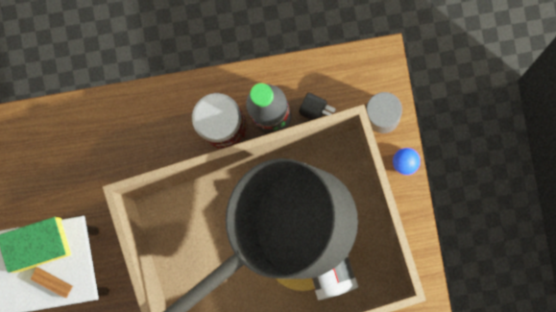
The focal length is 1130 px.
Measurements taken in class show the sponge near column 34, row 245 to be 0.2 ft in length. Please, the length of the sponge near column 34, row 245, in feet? It's 0.2 ft long.
